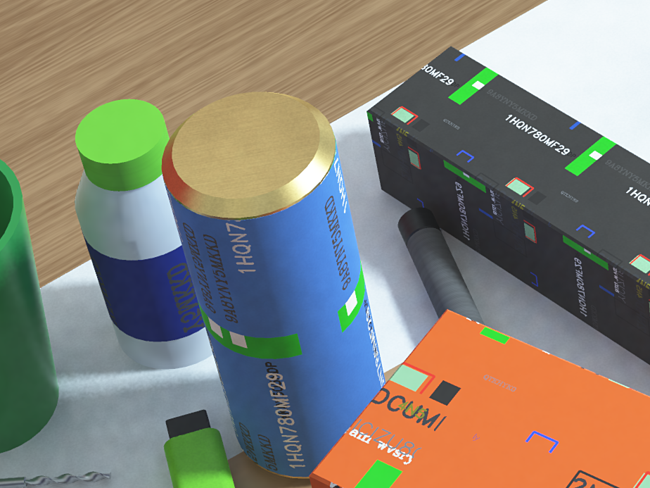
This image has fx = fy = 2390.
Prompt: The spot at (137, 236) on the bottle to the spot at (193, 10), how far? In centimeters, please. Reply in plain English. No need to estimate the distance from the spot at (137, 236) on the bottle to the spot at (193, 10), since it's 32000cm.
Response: 32000cm can't be right. It looks like about 137.3cm.

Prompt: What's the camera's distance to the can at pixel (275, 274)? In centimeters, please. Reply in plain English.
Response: Estimated at 71.8cm.

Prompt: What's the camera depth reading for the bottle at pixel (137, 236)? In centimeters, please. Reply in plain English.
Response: The bottle at pixel (137, 236) sits about 79.1cm away.

